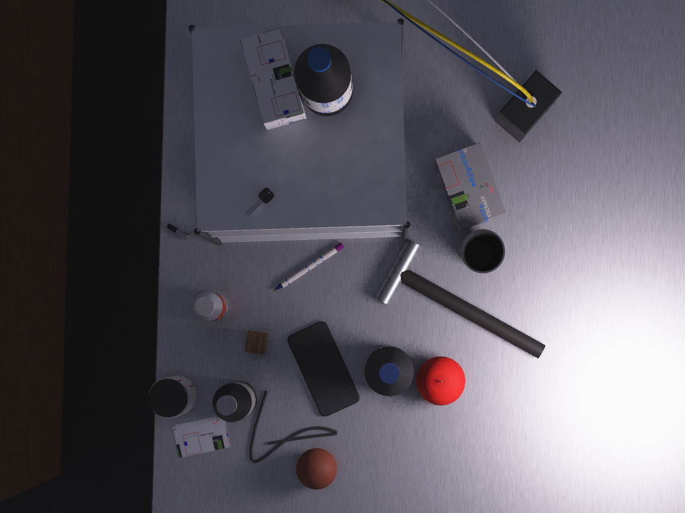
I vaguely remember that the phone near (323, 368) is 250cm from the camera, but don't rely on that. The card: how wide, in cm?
~5 cm
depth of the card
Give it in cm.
~287 cm
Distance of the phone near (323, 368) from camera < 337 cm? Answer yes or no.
Yes
